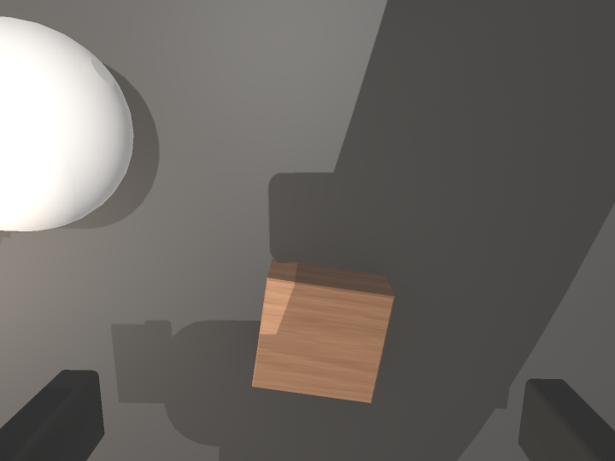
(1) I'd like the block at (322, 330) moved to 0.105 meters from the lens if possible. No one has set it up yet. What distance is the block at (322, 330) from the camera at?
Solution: Maybe 0.148 meters.
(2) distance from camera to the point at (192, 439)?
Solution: 0.184 meters from the camera.
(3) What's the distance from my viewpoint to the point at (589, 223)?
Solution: Somewhere near 0.16 meters.
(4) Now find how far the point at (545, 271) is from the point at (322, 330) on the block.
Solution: Looks like 0.087 meters.
